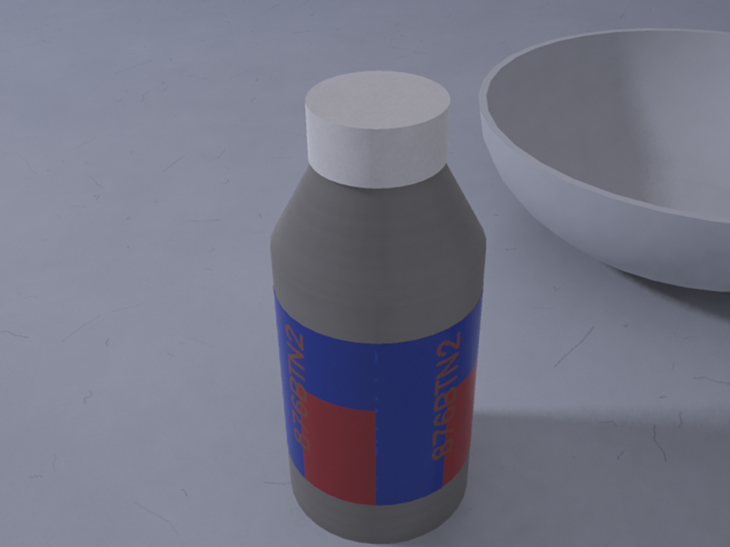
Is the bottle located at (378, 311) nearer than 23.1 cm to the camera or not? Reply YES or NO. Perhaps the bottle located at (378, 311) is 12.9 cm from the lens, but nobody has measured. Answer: YES
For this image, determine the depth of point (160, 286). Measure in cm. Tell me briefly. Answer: Depth: 31.6 cm.
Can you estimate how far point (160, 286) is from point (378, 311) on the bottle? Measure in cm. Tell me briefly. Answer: Looks like 15.9 cm.
